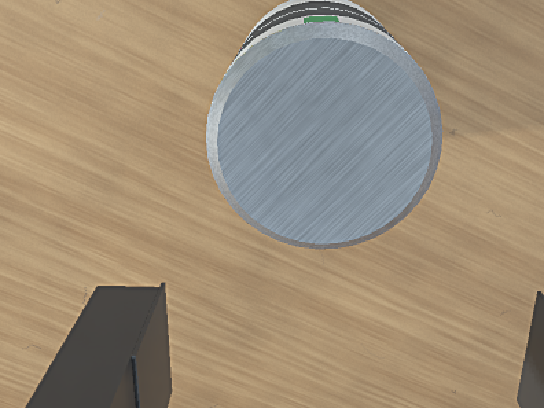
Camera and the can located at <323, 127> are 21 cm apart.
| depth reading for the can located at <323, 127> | 21 cm. |
